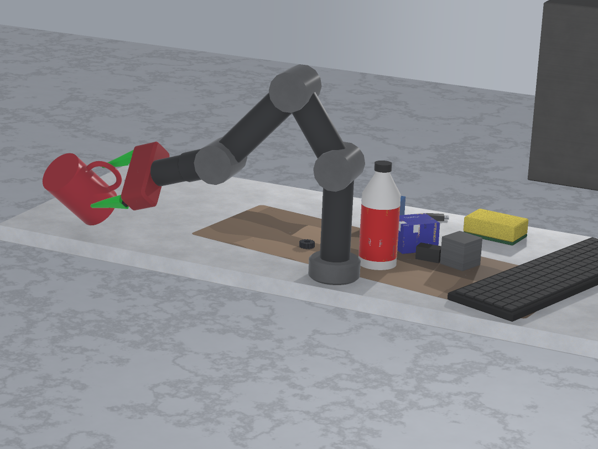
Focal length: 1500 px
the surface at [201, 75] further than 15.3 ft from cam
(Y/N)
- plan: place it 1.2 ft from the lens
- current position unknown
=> Y.
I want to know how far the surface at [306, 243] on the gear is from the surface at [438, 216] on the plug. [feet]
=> 1 ft.
